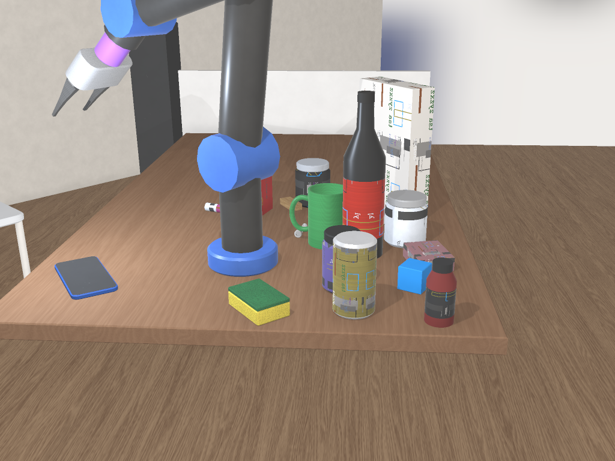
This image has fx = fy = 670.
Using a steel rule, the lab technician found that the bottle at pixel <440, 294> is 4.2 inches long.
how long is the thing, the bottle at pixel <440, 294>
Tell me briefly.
4.2 inches.

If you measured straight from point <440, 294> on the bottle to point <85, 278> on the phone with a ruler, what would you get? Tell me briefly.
24.1 inches

